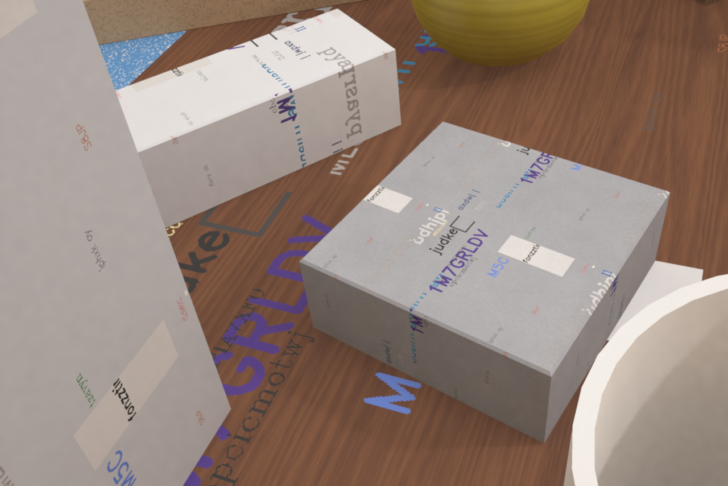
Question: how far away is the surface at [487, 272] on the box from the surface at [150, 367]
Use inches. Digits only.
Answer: 4

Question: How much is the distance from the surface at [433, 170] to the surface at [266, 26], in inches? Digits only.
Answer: 8

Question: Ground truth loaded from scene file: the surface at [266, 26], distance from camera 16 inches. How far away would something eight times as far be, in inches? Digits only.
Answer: 128

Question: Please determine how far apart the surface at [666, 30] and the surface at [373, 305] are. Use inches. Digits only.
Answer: 9

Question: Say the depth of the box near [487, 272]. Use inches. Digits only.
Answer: 9

